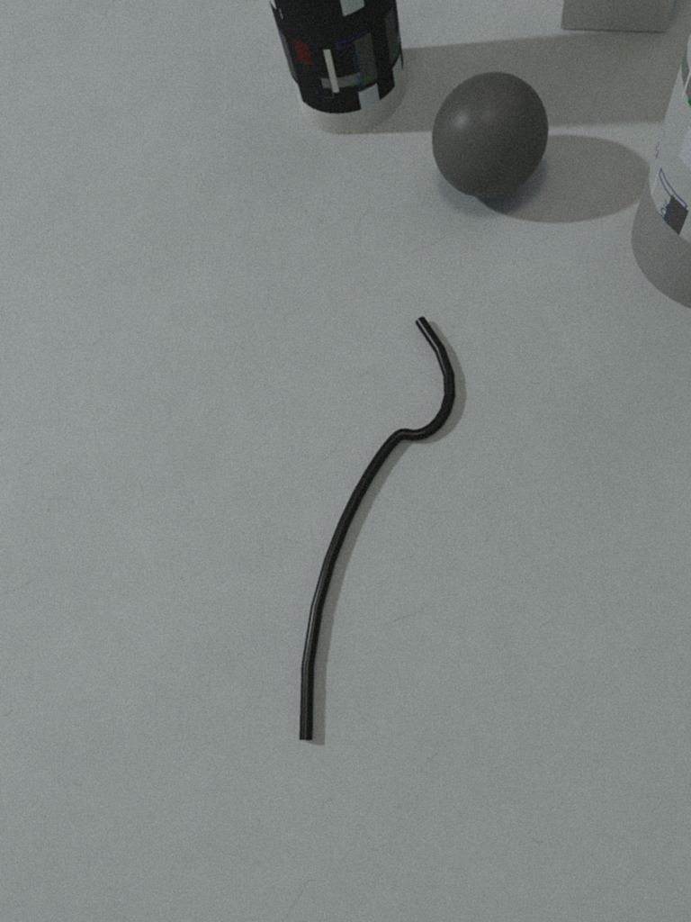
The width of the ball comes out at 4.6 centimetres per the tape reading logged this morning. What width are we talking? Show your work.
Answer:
Real size = 4.6 cm (your figure)
Answer: 4.6 cm
